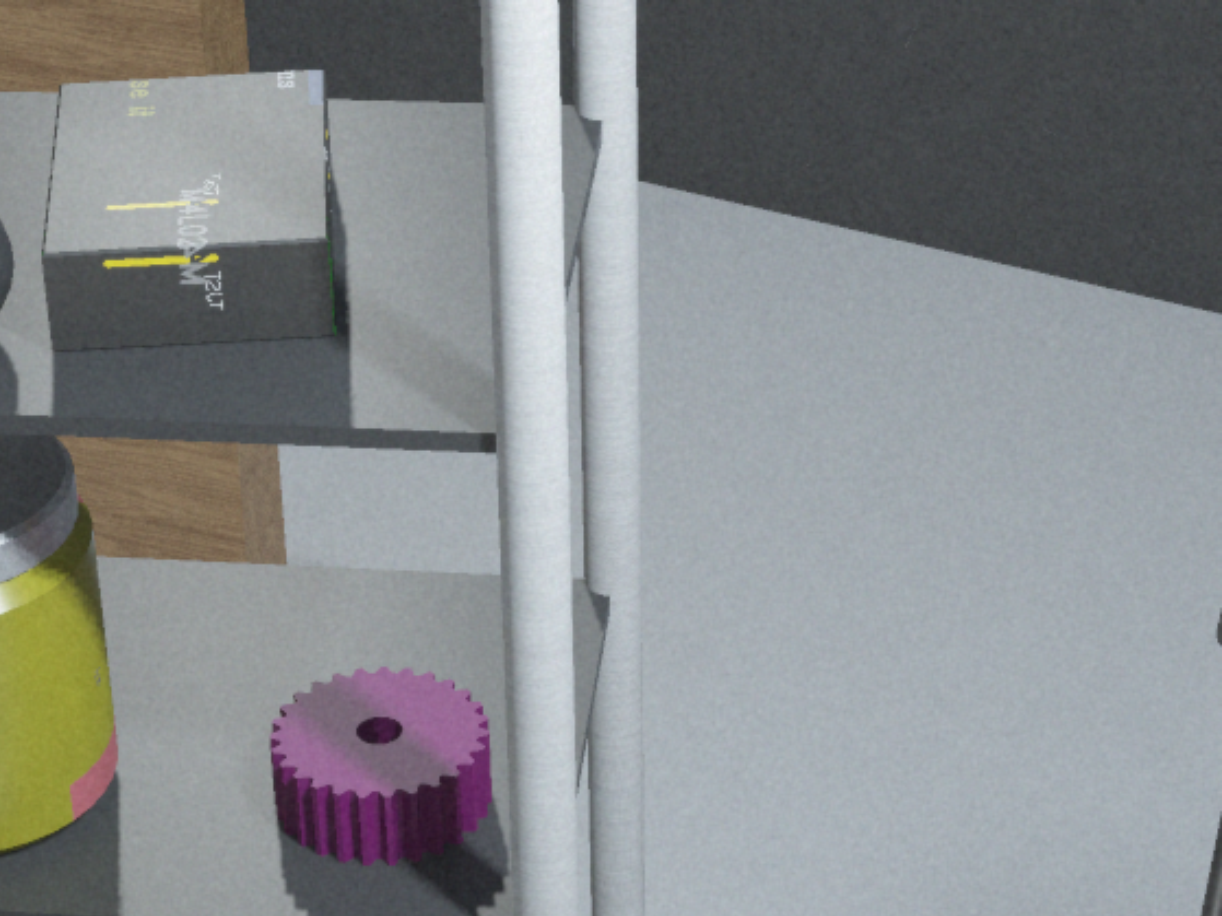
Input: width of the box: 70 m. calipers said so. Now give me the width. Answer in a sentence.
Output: I think there's been a mix-up: it looks like 70 mm, not 70 m.
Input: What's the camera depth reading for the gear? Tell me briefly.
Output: Estimated at 987 mm.
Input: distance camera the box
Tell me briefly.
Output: Roughly 909 mm from the viewpoint.
